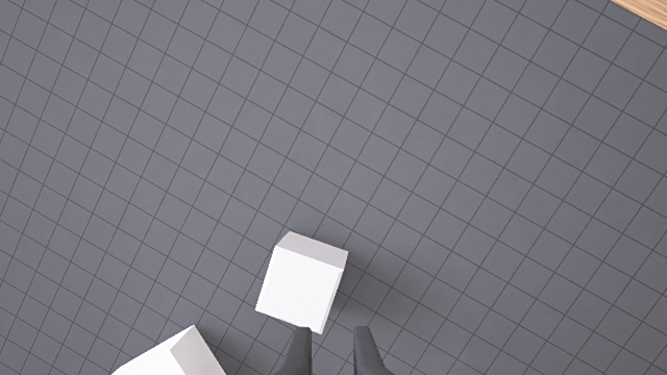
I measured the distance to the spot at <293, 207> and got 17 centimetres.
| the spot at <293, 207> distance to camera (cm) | 17 |
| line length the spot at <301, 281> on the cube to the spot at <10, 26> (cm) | 16.7 |
